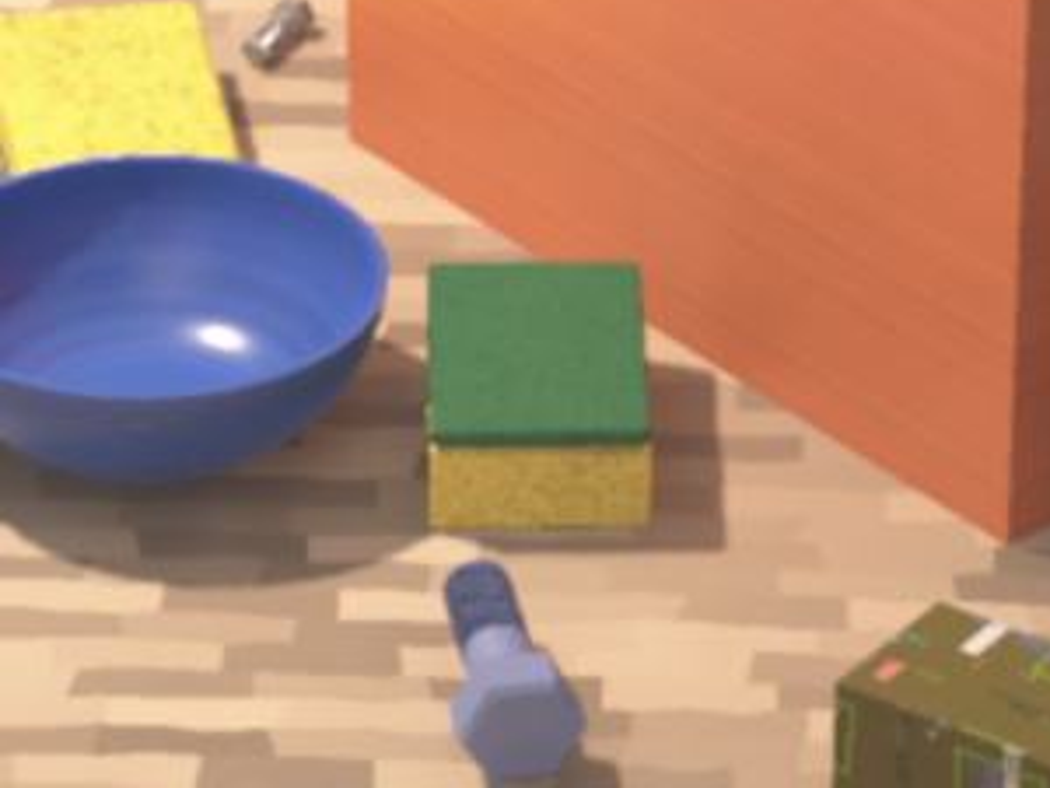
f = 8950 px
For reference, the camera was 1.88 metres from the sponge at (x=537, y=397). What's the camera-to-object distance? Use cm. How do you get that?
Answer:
Depth = 188.0 cm (as stated)
So the depth is 188.0 cm.
